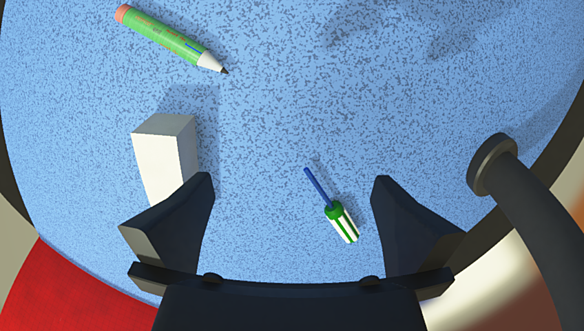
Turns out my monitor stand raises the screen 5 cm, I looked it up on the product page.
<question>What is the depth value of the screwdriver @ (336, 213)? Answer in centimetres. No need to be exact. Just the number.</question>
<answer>21</answer>
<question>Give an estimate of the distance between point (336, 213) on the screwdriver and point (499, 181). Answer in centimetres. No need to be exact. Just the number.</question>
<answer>19</answer>
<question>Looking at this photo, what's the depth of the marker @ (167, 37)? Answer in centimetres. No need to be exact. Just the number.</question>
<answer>11</answer>
